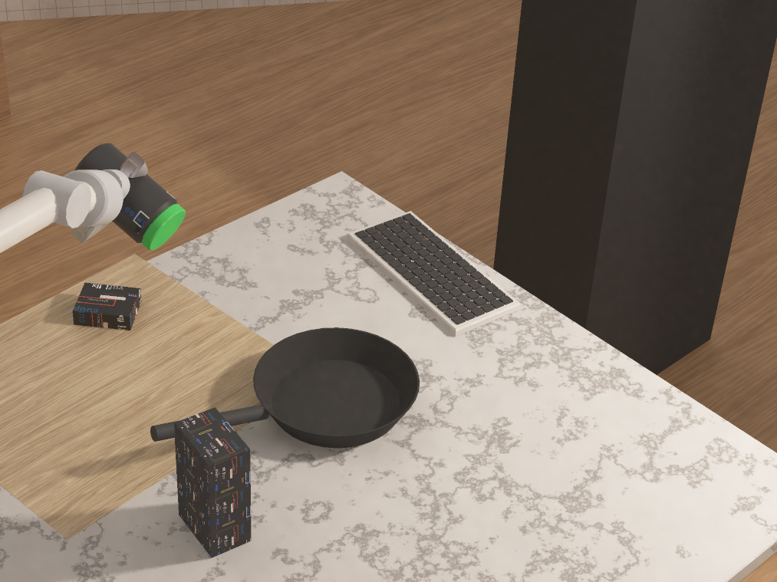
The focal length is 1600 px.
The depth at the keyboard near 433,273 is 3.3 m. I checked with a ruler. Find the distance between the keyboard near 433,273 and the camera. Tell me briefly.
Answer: 3.3 m from the camera.
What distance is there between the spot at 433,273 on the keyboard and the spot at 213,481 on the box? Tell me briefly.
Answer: Straight line: 0.89 m.
